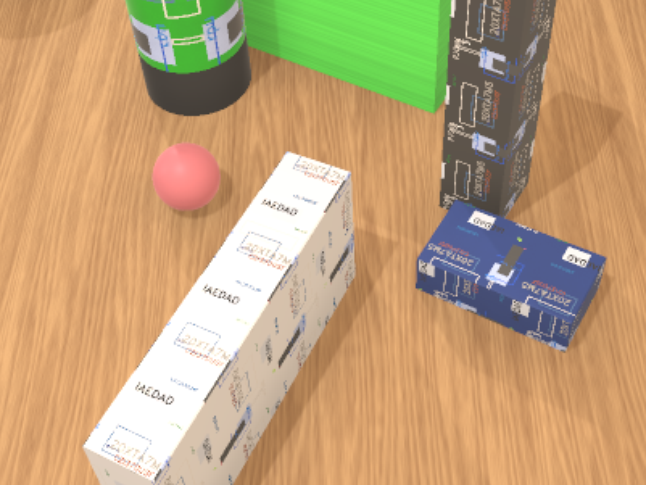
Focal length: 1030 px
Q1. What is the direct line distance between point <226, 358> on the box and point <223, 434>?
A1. ~0.045 m.

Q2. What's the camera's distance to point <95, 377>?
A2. ~0.579 m.

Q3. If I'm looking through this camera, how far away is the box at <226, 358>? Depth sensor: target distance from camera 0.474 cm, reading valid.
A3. It looks closer to 0.474 m, so I'd double-check that 0.474 cm.

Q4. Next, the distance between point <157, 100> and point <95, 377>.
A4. ~0.22 m.

